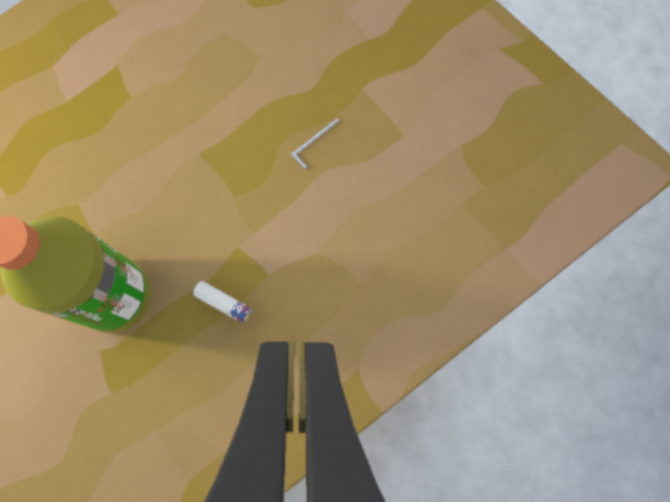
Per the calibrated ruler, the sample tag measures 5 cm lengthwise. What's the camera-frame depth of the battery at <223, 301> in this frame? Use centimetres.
The depth is 43 cm.
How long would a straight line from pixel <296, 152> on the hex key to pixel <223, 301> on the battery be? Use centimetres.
I'd say 15 cm.
